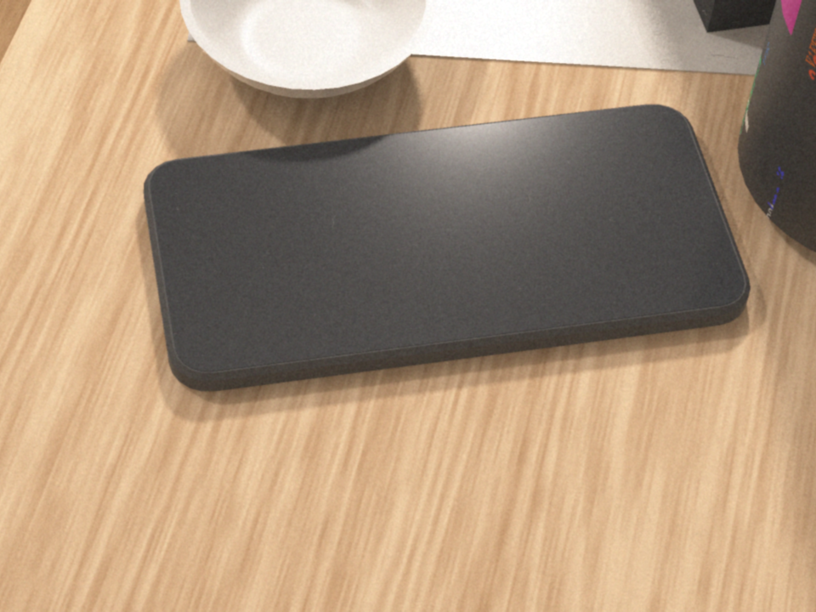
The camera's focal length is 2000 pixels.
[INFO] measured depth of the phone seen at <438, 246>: 0.55 m.
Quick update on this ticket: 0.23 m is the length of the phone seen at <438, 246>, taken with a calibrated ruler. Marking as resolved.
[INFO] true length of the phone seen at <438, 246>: 0.23 m.
